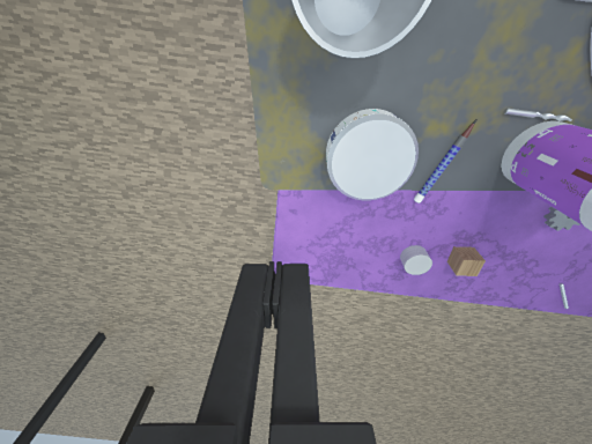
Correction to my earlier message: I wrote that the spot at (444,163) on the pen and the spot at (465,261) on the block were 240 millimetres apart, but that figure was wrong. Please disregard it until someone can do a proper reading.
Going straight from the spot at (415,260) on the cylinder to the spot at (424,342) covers 1955 millimetres.
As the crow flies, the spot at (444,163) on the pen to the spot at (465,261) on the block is 130 millimetres.
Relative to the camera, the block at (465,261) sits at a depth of 311 millimetres.
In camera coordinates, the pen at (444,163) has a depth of 265 millimetres.
